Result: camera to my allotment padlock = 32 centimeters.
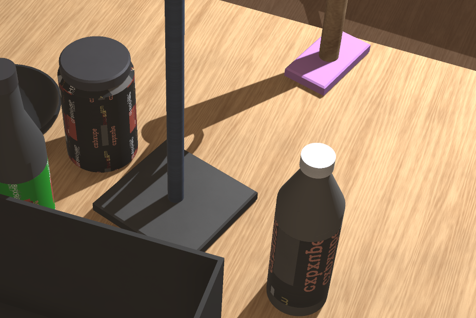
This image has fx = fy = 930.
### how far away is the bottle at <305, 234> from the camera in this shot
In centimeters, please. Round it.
83

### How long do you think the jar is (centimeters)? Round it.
15

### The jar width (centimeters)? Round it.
8

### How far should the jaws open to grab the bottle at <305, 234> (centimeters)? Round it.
6

